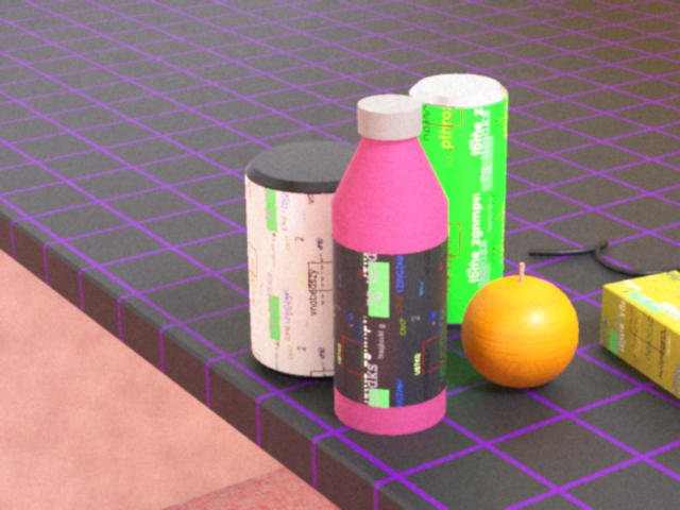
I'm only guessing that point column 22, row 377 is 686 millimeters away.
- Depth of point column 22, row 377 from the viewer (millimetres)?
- approx. 1967 millimeters
